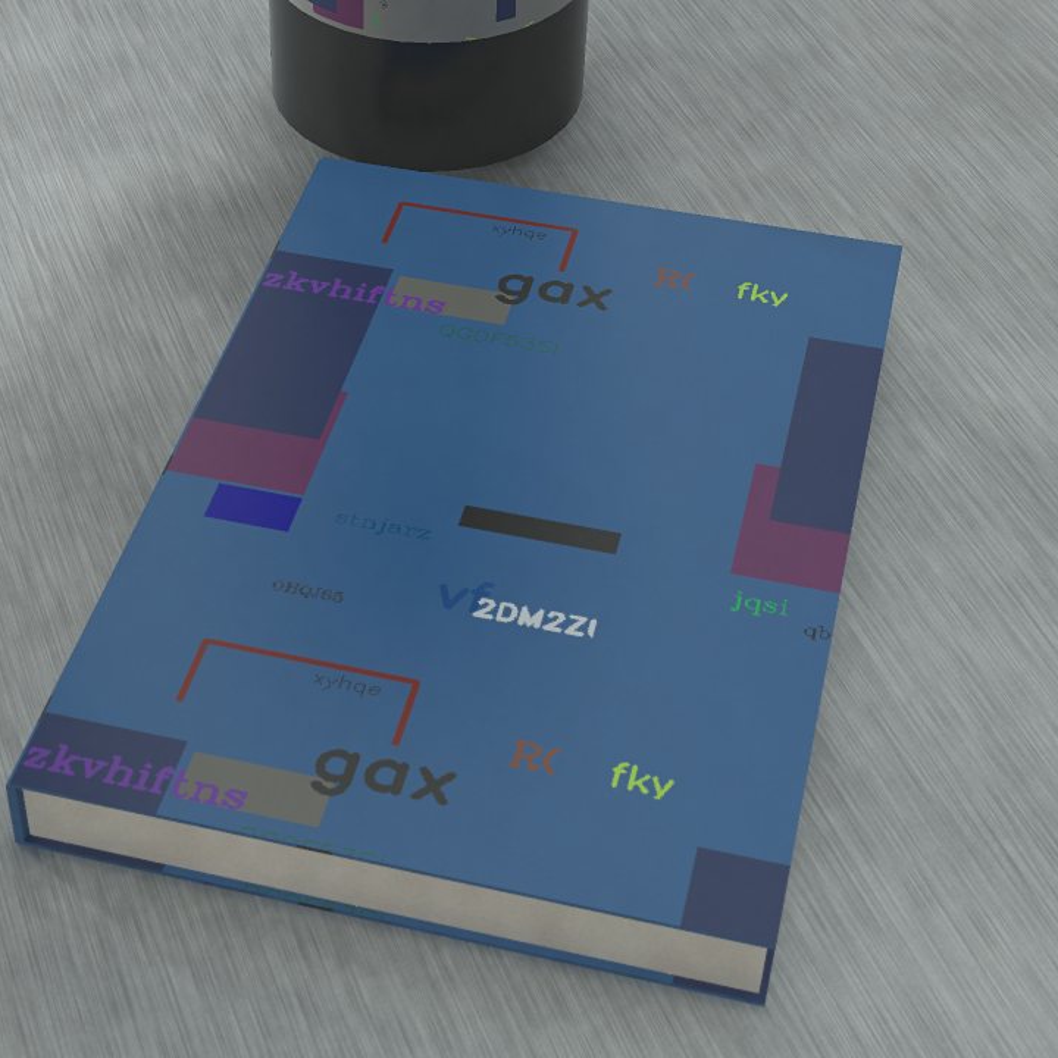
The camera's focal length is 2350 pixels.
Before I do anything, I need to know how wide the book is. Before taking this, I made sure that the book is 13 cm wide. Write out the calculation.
Actual size = 13.0 cm, as given
There's nothing to calculate: the width is 13.0 cm.
